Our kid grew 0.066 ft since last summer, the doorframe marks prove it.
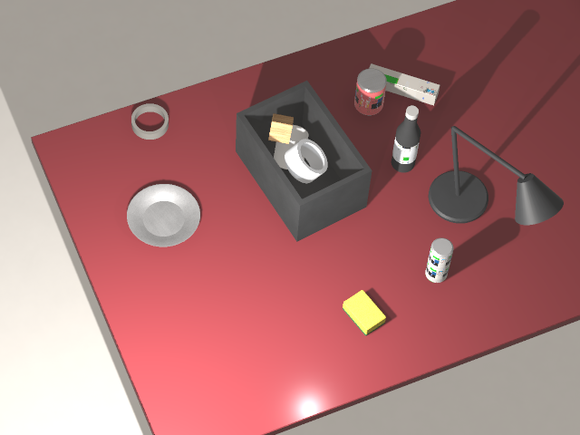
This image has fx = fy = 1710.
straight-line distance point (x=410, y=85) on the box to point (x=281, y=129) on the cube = 1.4 ft
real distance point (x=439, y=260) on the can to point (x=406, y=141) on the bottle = 1.1 ft
